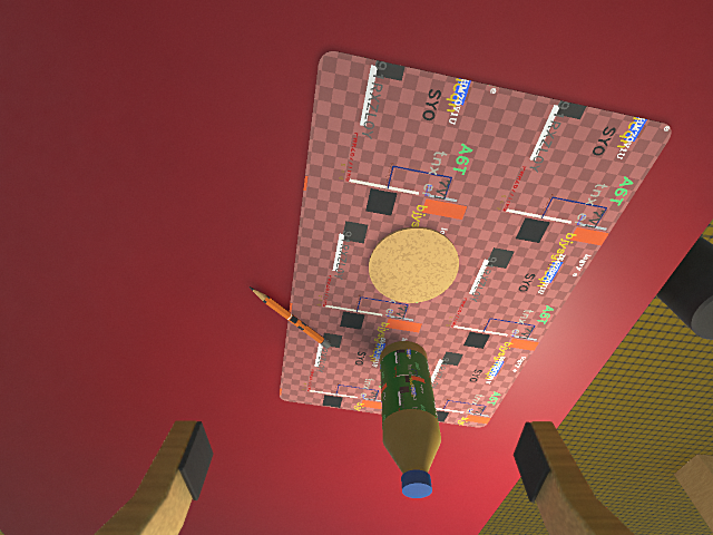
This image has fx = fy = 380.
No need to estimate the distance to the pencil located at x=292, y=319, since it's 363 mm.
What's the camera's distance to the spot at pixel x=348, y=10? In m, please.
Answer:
0.233
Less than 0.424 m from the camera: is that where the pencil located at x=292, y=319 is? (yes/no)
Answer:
yes
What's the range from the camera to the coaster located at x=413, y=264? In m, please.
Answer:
0.33
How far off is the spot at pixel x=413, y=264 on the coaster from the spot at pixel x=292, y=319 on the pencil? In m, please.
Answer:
0.127
